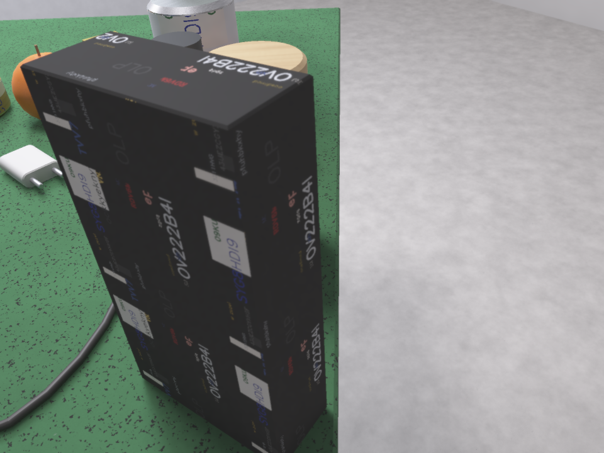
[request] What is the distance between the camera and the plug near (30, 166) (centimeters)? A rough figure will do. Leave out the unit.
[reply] 43
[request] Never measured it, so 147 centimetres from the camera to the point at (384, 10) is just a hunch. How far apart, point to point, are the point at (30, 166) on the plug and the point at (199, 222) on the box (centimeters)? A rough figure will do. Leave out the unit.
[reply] 33
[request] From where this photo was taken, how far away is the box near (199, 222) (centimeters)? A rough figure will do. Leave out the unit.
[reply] 16
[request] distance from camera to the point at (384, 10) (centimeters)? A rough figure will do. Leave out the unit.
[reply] 313
